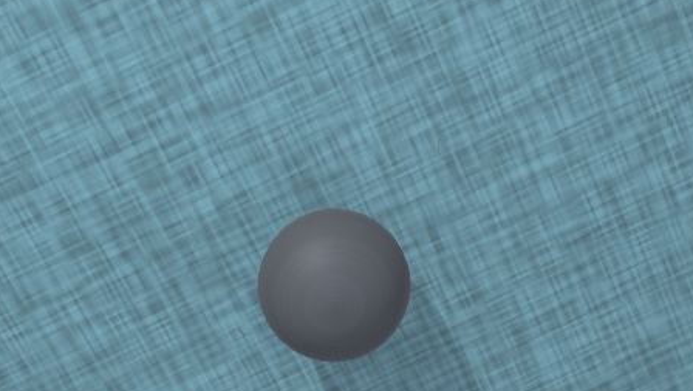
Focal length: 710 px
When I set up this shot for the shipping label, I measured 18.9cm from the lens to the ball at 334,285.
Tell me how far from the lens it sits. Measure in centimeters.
18.9
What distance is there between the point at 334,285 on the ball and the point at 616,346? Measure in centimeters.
11.3
